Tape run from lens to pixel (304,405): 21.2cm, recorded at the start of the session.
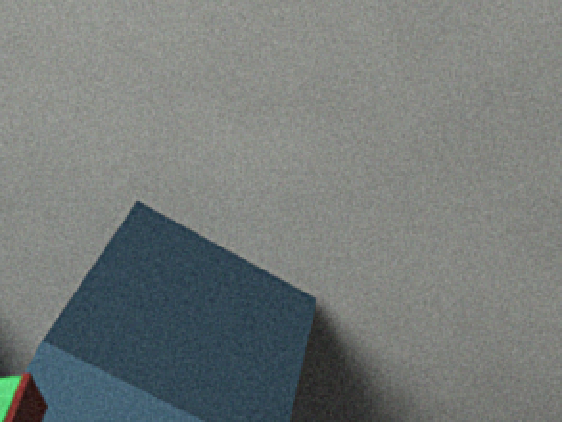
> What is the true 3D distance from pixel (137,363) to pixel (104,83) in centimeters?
5.8cm
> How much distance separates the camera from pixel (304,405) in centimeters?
21.2cm
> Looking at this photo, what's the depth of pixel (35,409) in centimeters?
9.1cm
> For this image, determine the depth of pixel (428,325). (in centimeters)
19.7cm
